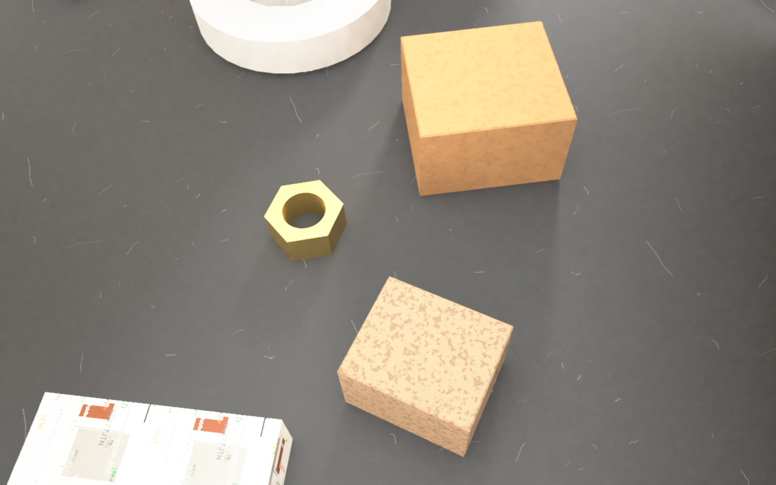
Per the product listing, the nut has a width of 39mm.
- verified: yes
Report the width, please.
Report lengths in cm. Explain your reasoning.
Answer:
Actual size = 3.9 cm, as given
No estimate is needed, so the answer is 3.9 cm.
